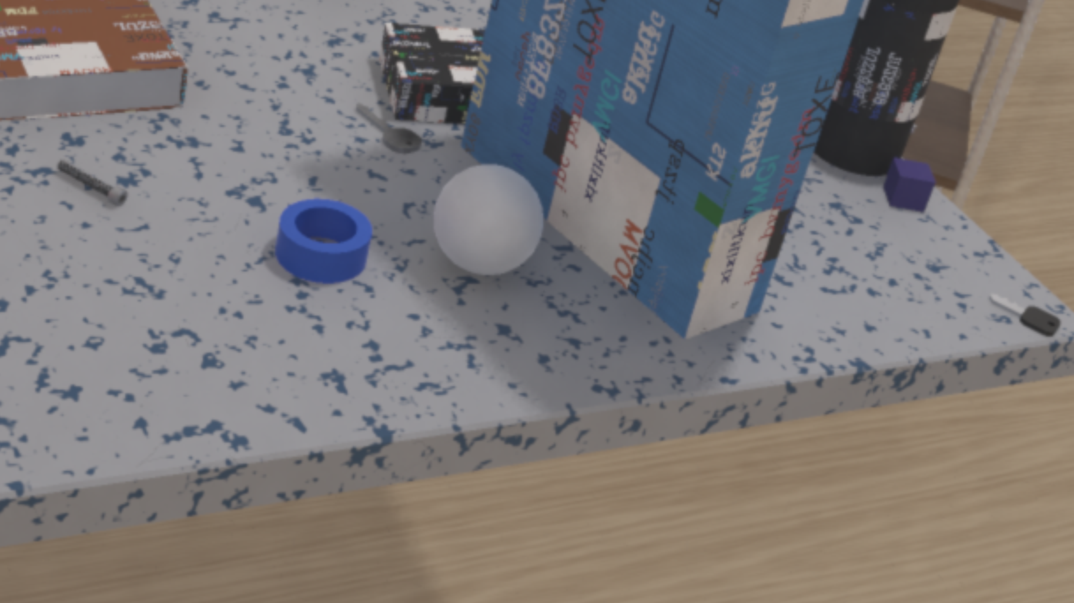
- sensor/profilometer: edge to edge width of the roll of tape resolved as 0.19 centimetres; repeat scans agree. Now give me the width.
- About 4.6 centimetres, going by the photo. Is 0.19 centimetres a typo?
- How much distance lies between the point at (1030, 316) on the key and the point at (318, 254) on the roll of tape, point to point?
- ~39.8 centimetres
